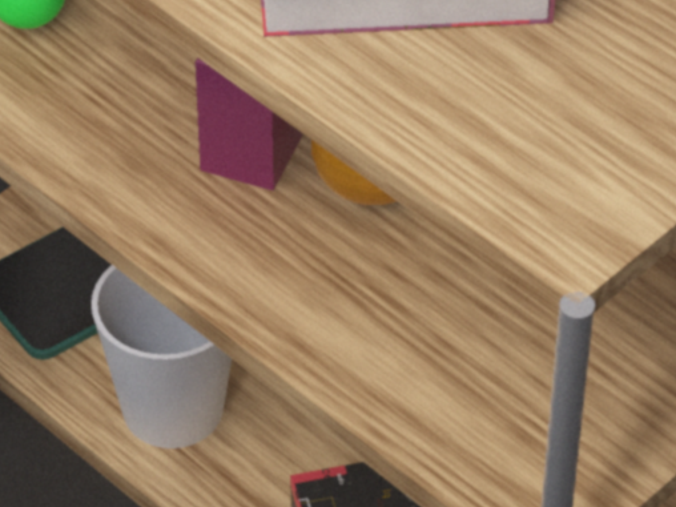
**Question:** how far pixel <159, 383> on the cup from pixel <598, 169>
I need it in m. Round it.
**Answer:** 0.4 m

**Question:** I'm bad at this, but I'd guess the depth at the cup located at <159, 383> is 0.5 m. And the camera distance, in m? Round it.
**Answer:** 1.6 m

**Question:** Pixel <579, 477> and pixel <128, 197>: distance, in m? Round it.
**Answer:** 0.3 m

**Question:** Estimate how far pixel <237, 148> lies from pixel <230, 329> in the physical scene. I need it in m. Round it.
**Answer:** 0.1 m

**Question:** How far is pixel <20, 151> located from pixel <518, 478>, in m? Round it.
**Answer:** 0.3 m

